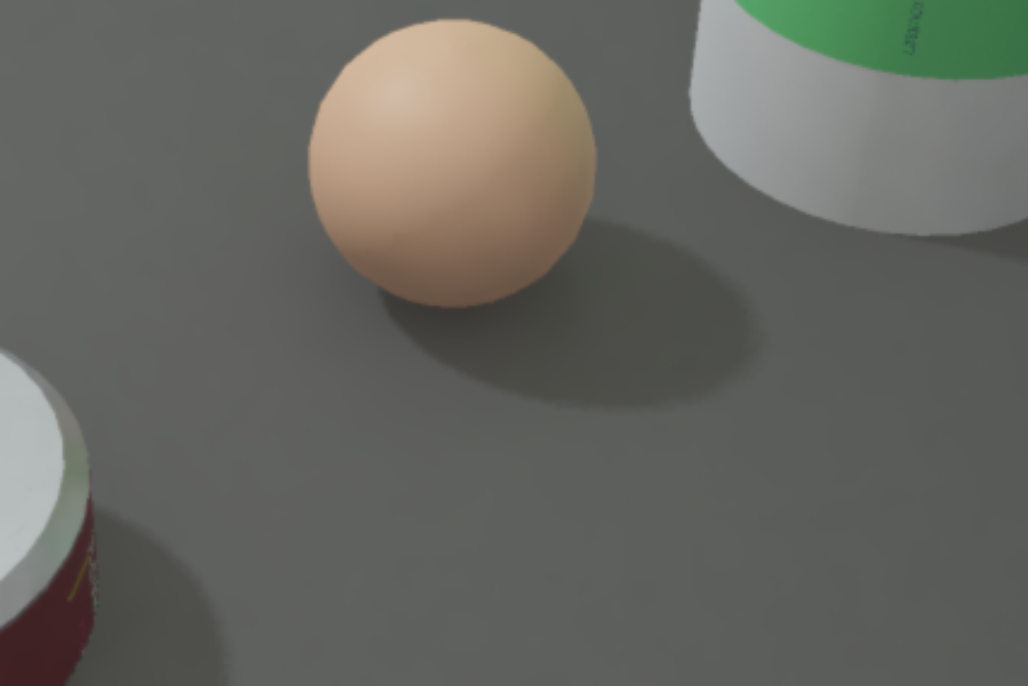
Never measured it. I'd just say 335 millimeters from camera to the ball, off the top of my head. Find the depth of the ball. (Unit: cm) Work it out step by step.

Real size ≈ 5.5 cm
Edges: (336, 85), (572, 242)
Apparent size = sqrt((572 - 336)^2 + (242 - 85)^2) = 283 px
Focal length ≈ 2200 px
Distance = focal length * real size / apparent size = 2200 * 5.5 / 283 = 42.8 cm
